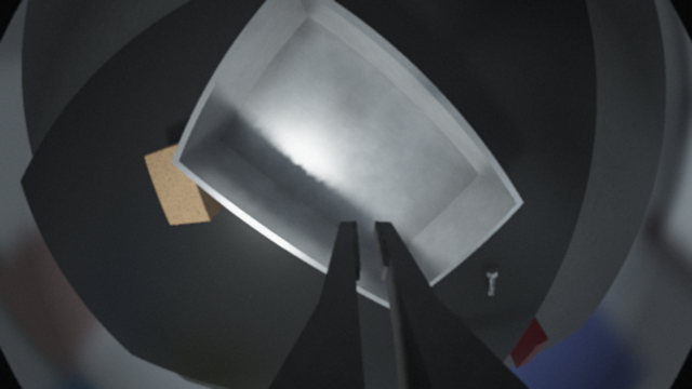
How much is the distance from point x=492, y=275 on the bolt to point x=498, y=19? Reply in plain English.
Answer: About 0.378 m apart.
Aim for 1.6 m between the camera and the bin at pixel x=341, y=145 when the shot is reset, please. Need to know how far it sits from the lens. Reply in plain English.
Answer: 0.255 m from the camera.
